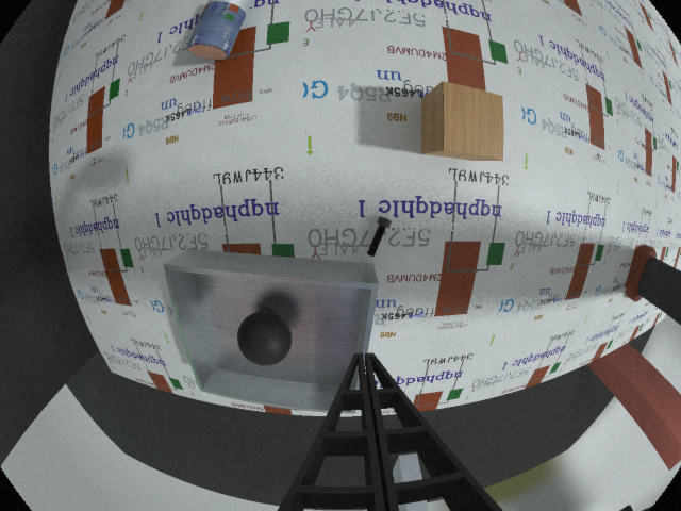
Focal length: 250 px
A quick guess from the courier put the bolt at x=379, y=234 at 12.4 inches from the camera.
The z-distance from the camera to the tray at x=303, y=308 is 7.6 inches.
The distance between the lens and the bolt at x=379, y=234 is 6.6 inches.
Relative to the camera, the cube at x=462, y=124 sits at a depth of 4.4 inches.
